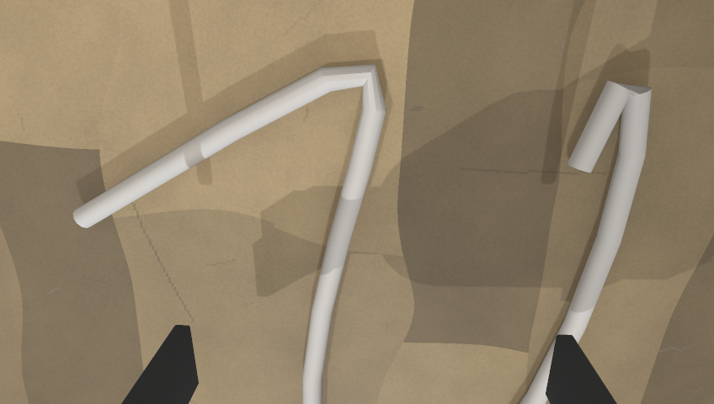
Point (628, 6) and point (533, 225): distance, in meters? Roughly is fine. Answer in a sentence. The vector from point (628, 6) to point (533, 225) has a length of 0.06 m.
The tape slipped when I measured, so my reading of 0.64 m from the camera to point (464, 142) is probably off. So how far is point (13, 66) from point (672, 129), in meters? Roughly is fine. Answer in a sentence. Going straight from point (13, 66) to point (672, 129) covers 0.19 m.
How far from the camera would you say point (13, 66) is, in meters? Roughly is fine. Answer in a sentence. The z-distance from the camera to point (13, 66) is 0.13 m.
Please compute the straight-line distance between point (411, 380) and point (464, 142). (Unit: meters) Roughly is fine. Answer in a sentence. The 3D distance between point (411, 380) and point (464, 142) comes to 0.09 m.
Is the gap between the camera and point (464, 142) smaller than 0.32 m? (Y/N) Y
